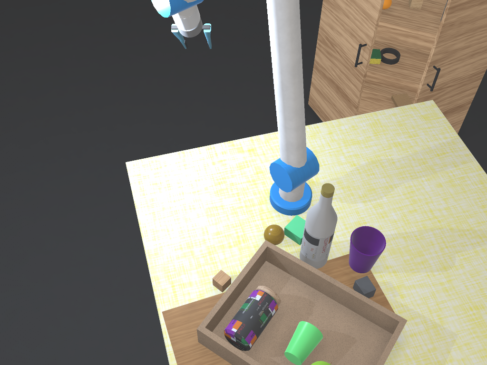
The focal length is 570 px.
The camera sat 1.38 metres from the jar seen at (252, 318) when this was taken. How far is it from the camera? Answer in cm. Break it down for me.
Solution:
Distance = 138.0 cm, as given
Answer: 138.0 cm
